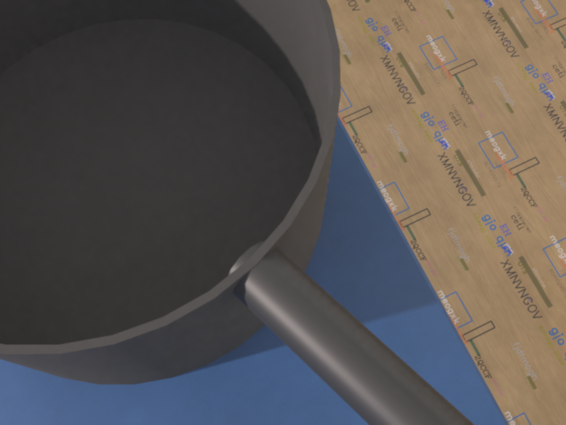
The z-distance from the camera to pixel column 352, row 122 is 1.095 m.
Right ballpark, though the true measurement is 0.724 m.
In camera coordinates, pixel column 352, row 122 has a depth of 0.724 m.
